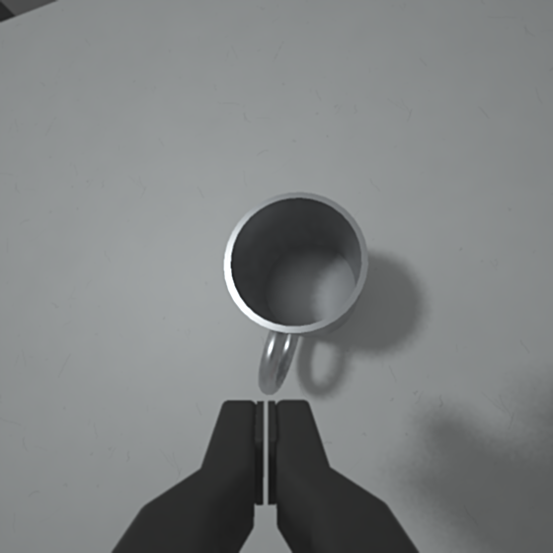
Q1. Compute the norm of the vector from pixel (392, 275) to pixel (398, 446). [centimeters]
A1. ~11.5 centimetres

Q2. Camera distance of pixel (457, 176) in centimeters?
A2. ~25.6 centimetres

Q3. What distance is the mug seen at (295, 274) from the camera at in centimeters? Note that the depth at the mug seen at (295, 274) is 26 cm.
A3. 26 centimetres

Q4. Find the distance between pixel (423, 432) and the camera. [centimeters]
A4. ~22.8 centimetres

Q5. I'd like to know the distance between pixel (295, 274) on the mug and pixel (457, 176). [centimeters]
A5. ~13.8 centimetres

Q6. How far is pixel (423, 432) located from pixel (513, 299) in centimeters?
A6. ~10.6 centimetres

